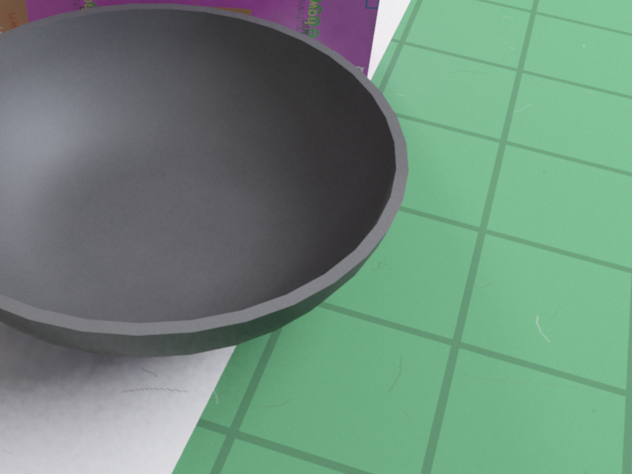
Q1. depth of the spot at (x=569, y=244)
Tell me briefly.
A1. Roughly 24.6 cm.

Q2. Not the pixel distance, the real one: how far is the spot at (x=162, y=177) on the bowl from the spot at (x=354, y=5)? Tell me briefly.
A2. Roughly 7.7 cm in a straight line.

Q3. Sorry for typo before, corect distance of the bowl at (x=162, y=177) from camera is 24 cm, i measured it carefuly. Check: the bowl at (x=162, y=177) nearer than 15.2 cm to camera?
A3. no

